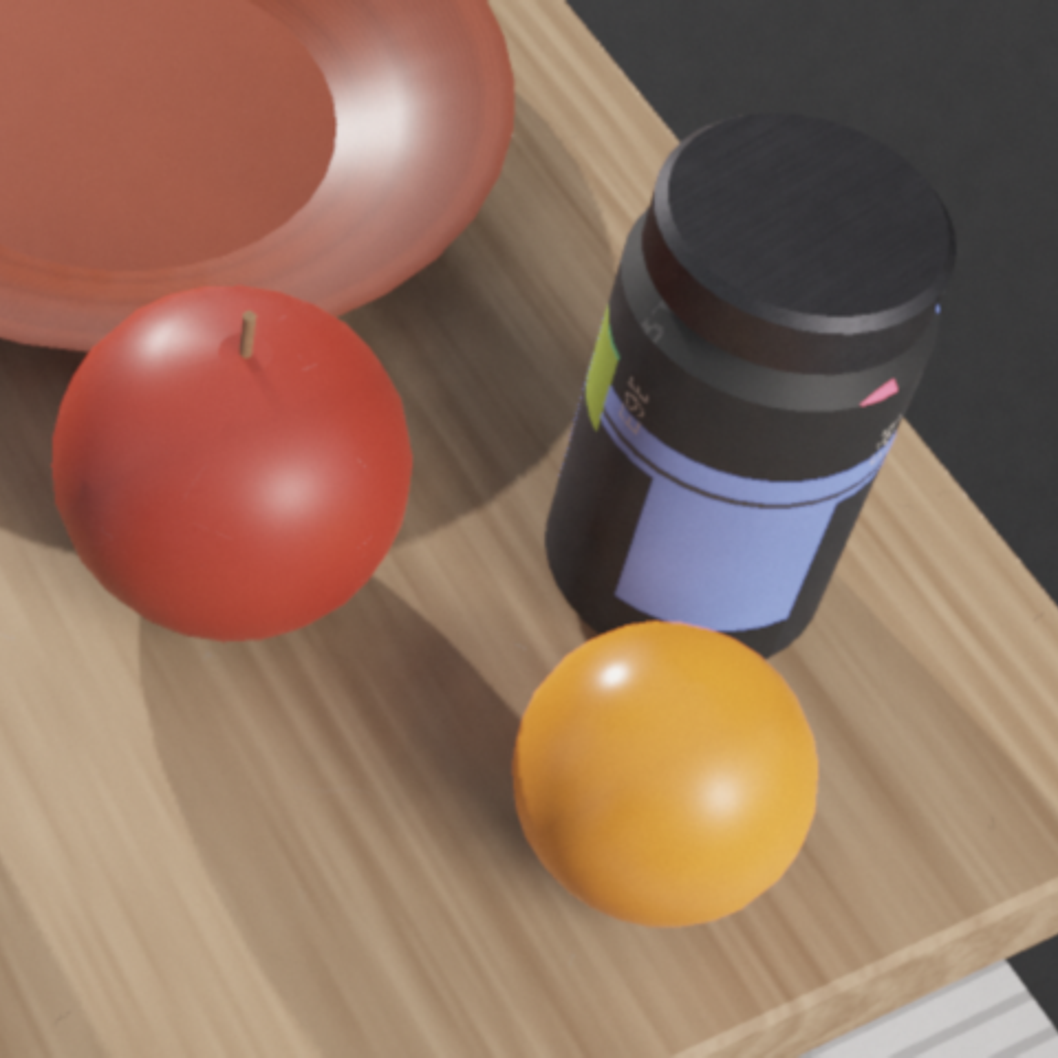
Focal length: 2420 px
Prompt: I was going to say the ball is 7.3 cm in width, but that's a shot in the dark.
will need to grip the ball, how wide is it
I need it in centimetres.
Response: Something like 5.4 cm.

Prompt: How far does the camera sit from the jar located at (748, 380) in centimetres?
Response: 43.2 cm, roughly.

